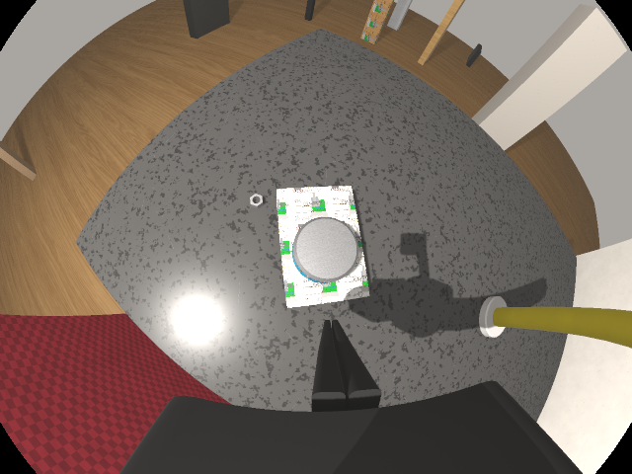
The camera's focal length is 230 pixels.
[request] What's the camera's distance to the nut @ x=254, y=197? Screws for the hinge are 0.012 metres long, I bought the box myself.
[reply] Close to 0.348 metres.
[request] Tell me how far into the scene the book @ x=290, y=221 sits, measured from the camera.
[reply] Its depth is about 0.321 metres.
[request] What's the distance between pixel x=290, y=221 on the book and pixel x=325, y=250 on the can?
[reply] Roughly 0.072 metres.
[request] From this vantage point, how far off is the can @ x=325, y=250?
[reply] The camera is 0.282 metres from the can @ x=325, y=250.
